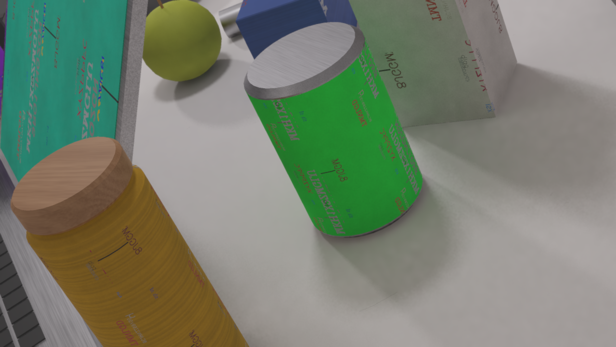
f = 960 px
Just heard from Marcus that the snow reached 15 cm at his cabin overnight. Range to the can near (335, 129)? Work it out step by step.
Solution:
Real size ≈ 12.6 cm
Endpoints: (290, 34), (386, 226)
Apparent size = √((386 − 290)² + (226 − 34)²) = 215 px
Depth = focal length × real size ÷ apparent size = 960 × 12.6 ÷ 215 = 56.3 cm
